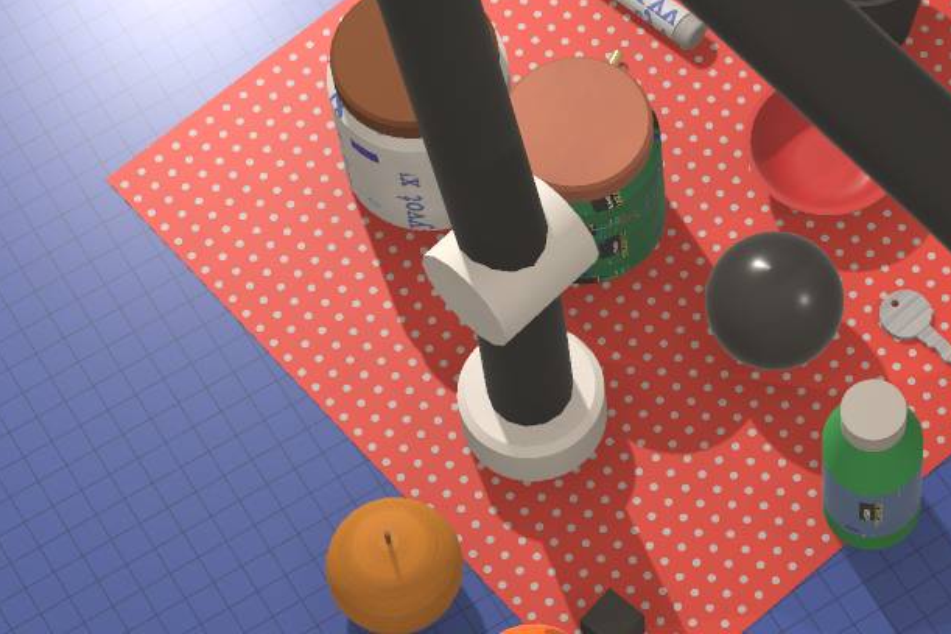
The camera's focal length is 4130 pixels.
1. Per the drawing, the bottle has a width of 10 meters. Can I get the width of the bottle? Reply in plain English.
That 10 meters doesn't fit this picture. I'd estimate 0.05 meters.
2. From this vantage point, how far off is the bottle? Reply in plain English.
1.87 meters.
